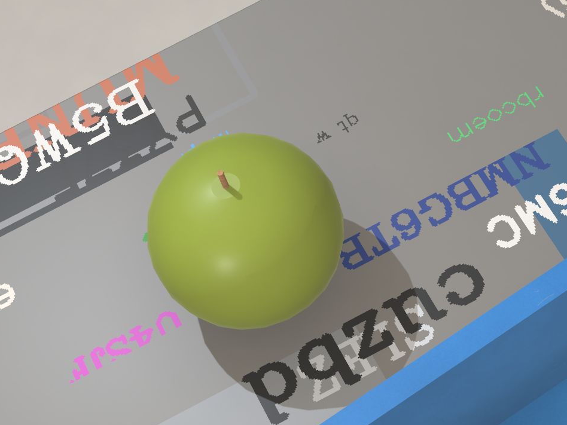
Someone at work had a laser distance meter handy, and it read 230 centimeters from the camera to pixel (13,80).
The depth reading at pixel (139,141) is 101.2 centimeters.
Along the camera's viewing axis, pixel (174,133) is 101 centimeters out.
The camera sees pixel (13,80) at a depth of 230 centimeters.
